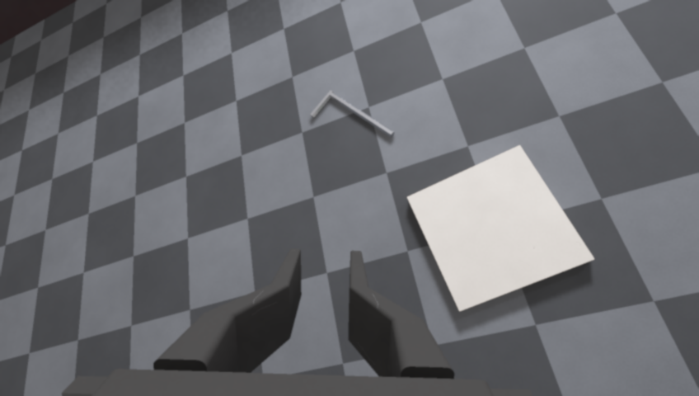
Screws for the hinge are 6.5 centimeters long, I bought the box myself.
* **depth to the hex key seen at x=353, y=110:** 25.3 centimeters
